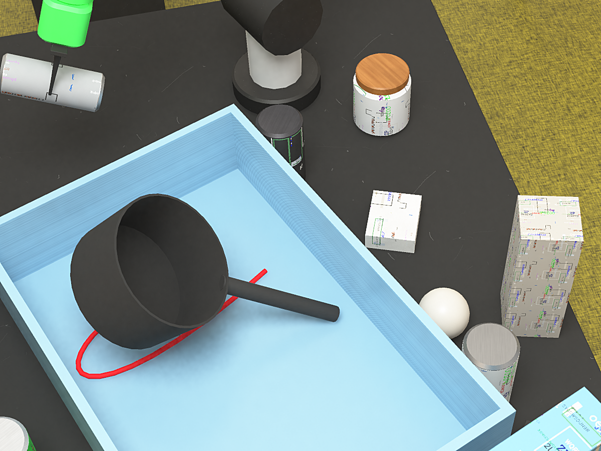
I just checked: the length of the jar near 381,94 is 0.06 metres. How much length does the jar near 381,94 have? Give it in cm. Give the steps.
Actual size ≈ 6.0 cm (as stated)
There's nothing to calculate: the length is 6.0 cm.
